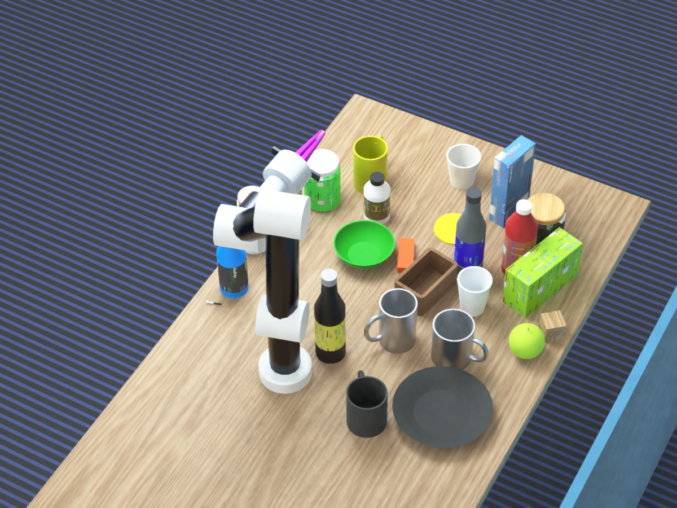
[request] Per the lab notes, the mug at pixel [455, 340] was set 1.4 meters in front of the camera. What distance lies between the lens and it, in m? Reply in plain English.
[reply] It's 1.4 meters away.
